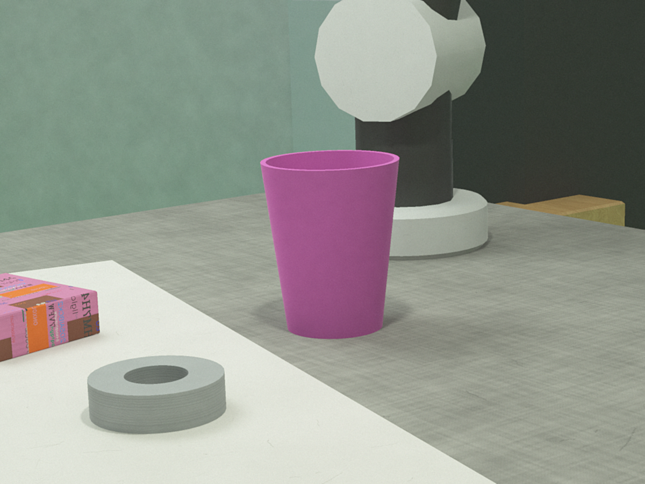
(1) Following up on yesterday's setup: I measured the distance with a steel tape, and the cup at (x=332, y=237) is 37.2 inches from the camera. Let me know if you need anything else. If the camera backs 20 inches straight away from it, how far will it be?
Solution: 57.2 inches
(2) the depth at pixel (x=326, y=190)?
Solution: about 36.8 inches
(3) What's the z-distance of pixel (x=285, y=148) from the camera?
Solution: about 149.4 inches
